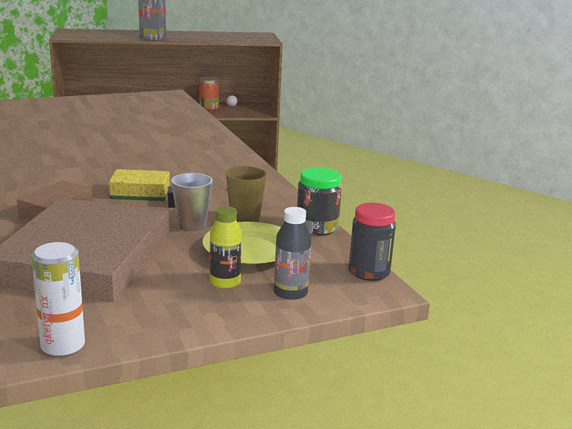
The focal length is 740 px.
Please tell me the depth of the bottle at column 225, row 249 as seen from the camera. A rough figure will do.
About 106 cm
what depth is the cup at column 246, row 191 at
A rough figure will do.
About 125 cm
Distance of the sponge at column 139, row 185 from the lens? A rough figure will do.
About 135 cm
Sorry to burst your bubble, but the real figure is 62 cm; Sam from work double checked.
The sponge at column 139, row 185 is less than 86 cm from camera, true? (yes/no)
Yes
